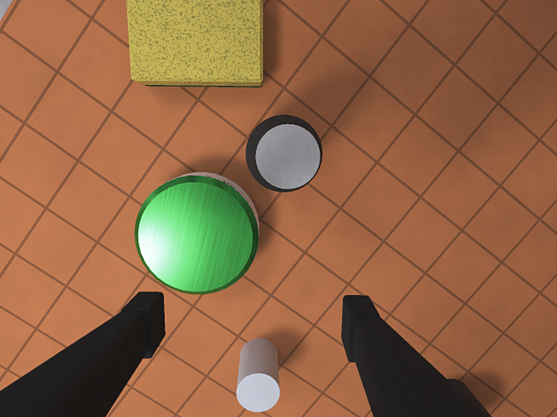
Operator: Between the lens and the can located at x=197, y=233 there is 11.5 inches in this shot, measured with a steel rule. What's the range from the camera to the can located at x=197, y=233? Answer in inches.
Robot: 11.5 inches
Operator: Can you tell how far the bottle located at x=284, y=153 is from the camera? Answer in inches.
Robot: Around 7.9 inches
